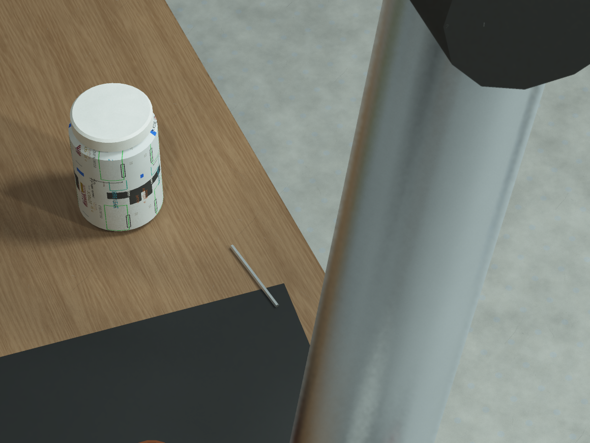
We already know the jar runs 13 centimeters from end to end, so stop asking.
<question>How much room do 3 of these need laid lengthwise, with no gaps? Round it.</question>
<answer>39 centimeters</answer>
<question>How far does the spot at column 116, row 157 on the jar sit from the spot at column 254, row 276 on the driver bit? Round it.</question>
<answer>16 centimeters</answer>
